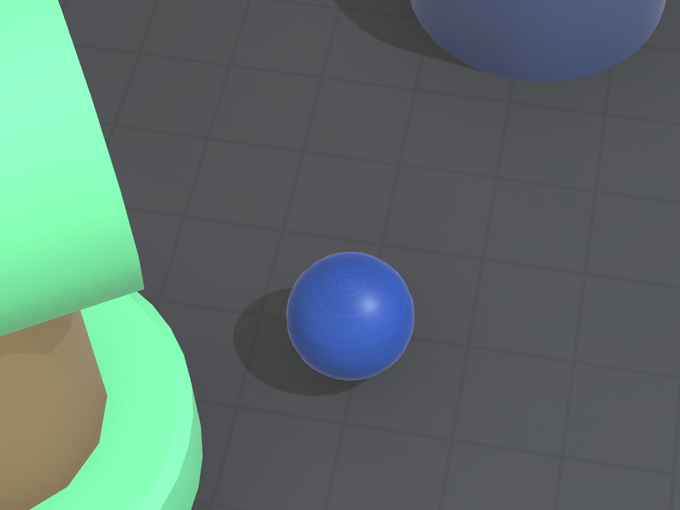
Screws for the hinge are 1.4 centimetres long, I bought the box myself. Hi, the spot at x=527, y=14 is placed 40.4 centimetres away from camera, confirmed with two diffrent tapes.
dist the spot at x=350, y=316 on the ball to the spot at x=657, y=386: 7.8 centimetres
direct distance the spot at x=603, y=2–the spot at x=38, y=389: 18.4 centimetres
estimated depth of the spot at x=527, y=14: 40.4 centimetres
